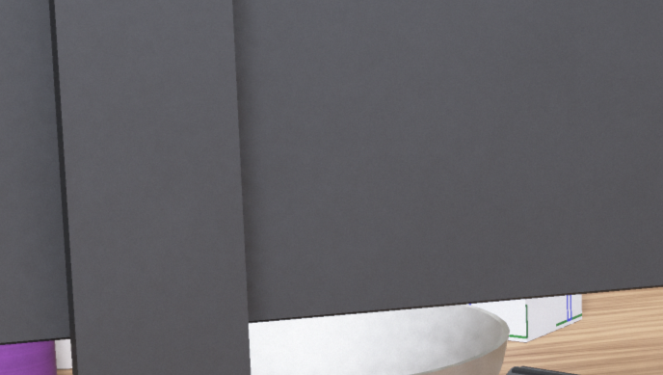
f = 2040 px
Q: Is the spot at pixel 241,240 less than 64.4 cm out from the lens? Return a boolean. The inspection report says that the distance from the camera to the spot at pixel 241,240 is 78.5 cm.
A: False.
